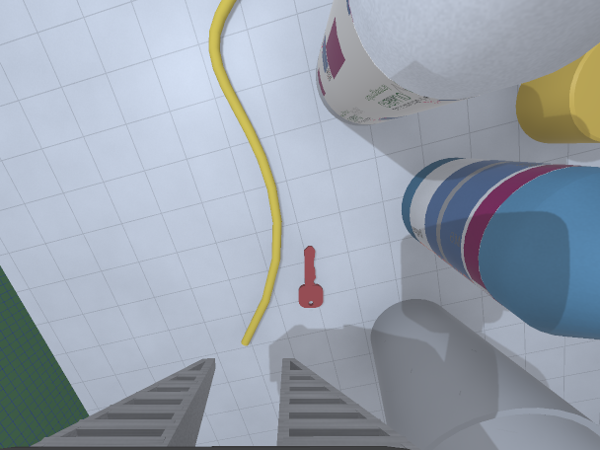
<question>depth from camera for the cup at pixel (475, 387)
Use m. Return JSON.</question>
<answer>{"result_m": 0.125}</answer>
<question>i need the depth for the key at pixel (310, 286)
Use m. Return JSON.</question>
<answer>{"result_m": 0.21}</answer>
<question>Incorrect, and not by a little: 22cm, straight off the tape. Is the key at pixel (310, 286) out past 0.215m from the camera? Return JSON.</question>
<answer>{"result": true}</answer>
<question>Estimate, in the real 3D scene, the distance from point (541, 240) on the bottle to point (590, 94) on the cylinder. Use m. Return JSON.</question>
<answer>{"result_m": 0.114}</answer>
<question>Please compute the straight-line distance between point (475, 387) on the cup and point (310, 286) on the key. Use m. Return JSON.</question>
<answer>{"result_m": 0.117}</answer>
